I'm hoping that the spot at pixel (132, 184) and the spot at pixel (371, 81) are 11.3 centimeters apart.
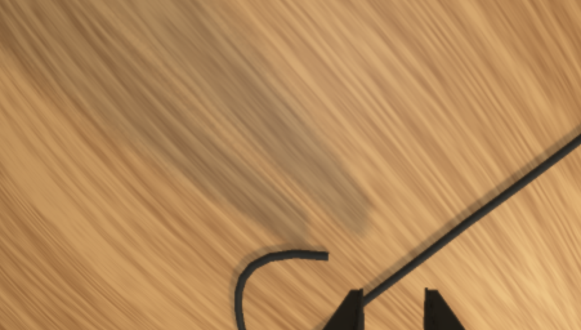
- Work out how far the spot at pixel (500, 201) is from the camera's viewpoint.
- 12.7 centimeters.
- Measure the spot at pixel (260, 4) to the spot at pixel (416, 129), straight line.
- 6.5 centimeters.
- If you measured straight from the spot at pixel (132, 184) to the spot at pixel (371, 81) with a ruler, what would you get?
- 9.3 centimeters.
